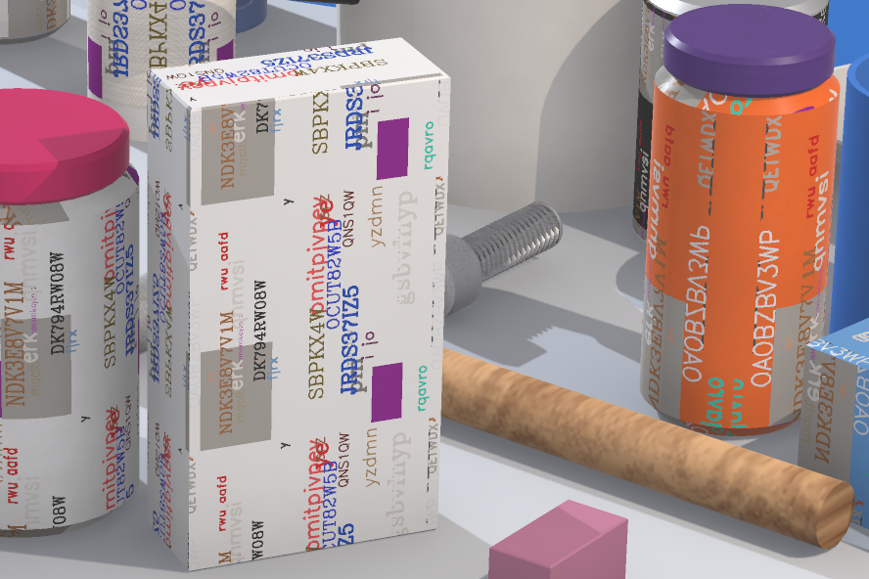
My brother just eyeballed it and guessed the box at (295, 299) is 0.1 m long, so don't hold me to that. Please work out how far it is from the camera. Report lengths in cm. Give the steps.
Actual size ~ 17.6 cm
Endpoints: (298, 51), (298, 552)
Apparent size = 552 - 51 = 501 px
Focal length ~ 4440 px
Depth = focal length * actual size / apparent size = 4440 * 17.6 / 501 = 156.0 cm
